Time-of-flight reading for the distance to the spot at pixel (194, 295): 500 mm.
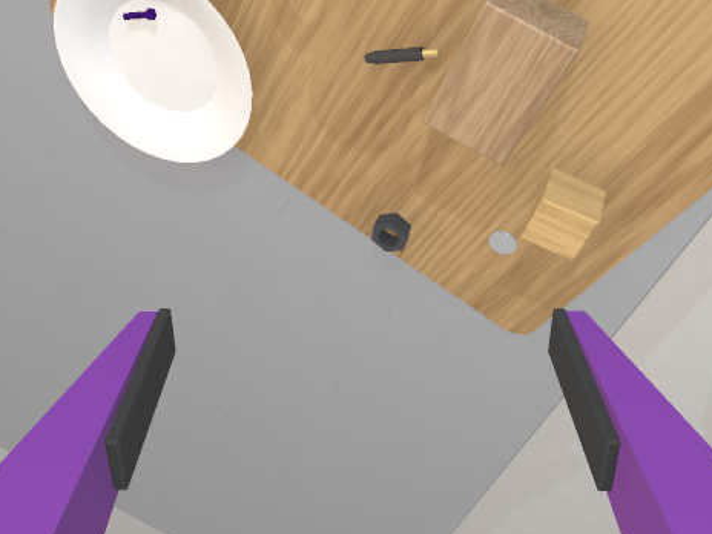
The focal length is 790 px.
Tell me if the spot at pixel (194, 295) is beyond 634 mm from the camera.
No.
